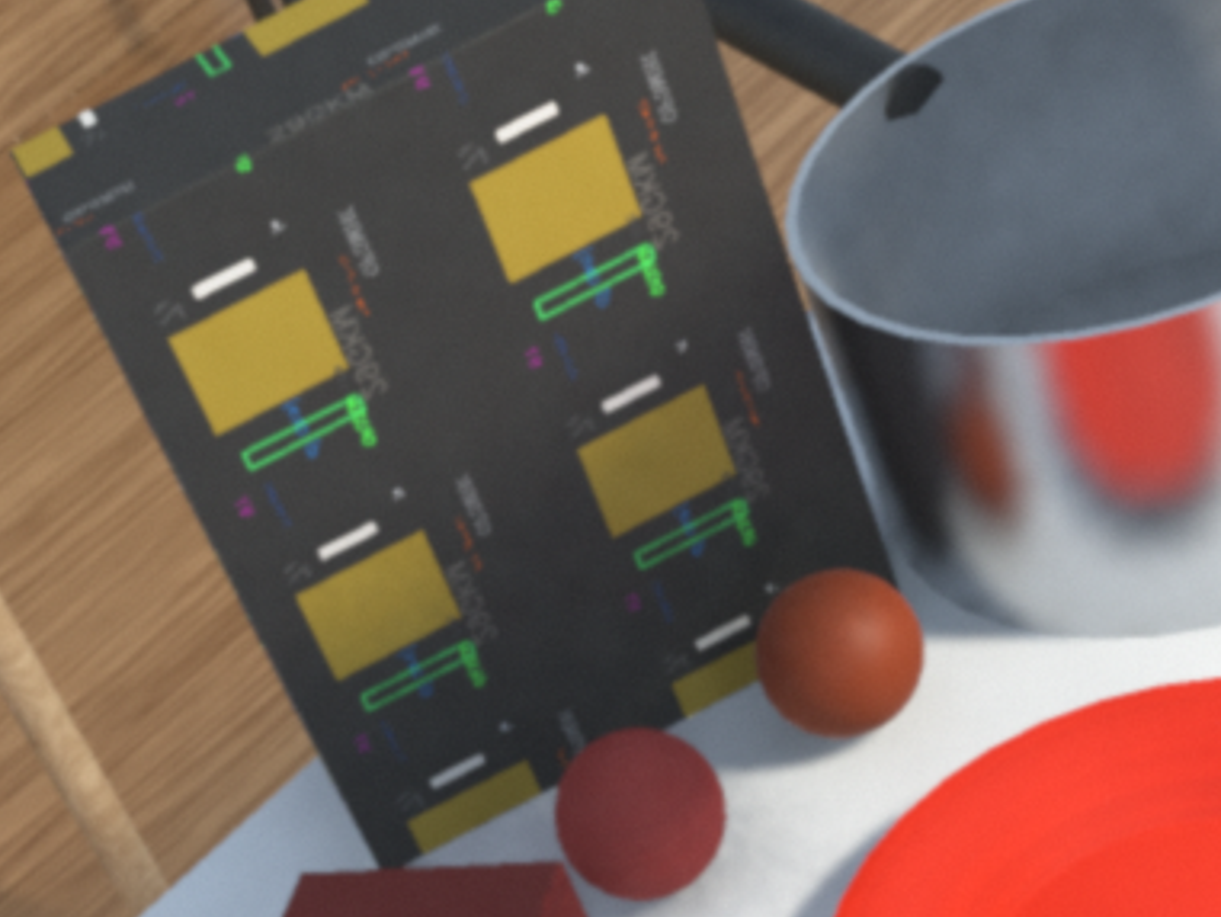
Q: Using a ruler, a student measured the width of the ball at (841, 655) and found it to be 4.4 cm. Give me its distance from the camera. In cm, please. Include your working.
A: Physical size = 4.4 cm (your figure)
Edges: (757, 654), (921, 654)
Apparent size = 921 − 757 = 164 px
Focal length ≈ 3110 px
Distance from the camera = focal length × physical size ÷ apparent size = 3110 × 4.4 ÷ 164 = 83.4 cm
